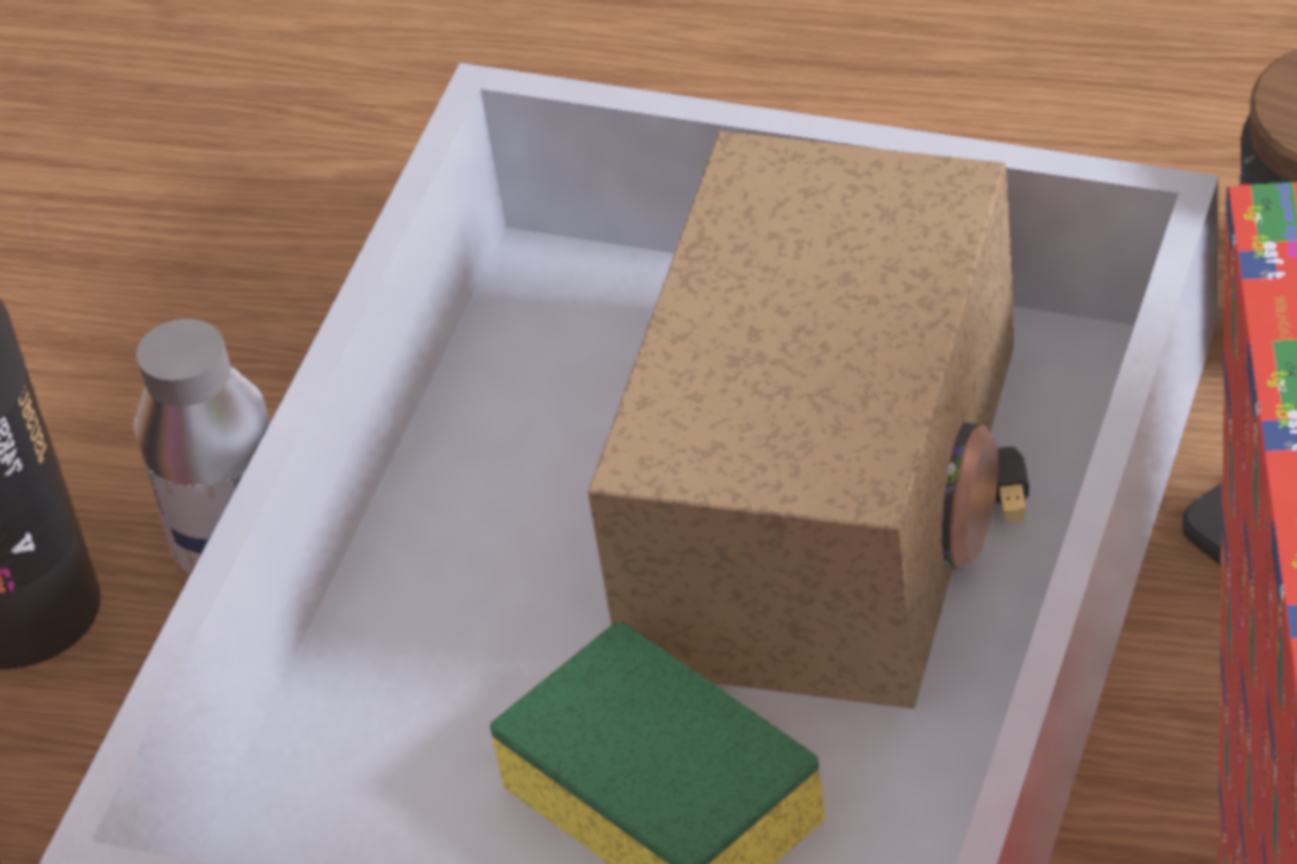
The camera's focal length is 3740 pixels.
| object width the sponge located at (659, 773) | 0.07 meters |
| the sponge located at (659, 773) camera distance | 1.27 meters |
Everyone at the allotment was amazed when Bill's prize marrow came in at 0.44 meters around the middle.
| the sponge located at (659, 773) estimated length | 0.1 meters |
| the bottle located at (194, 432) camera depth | 1.31 meters |
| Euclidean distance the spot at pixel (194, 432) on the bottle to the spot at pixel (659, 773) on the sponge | 0.21 meters |
